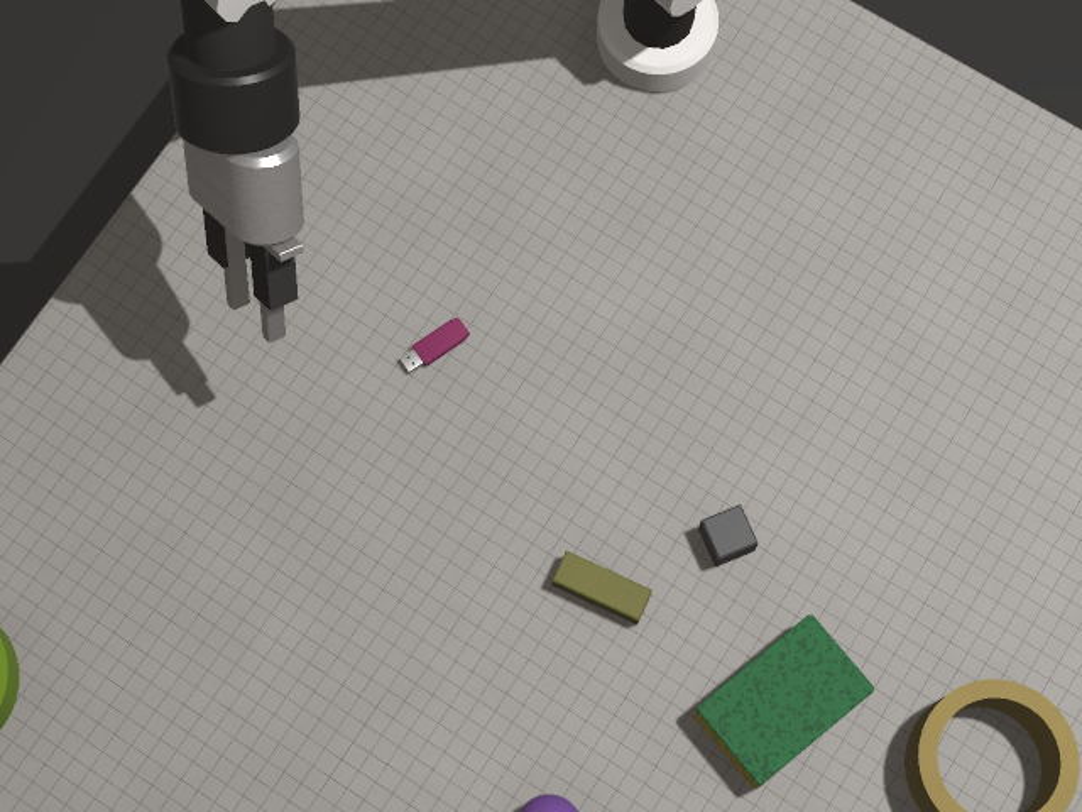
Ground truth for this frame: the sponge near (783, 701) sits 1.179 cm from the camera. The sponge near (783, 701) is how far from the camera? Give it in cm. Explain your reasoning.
1.179 cm can't be right, so I'll go by the picture.
Actual span ≈ 9.9 cm
Edge pixels: (723, 750), (843, 650)
Apparent span = sqrt((843 - 723)^2 + (750 - 650)^2) = 156 px
Focal length ≈ 1870 px
Distance from the camera = focal length * actual span / apparent span = 1870 * 9.9 / 156 = 118.7 cm
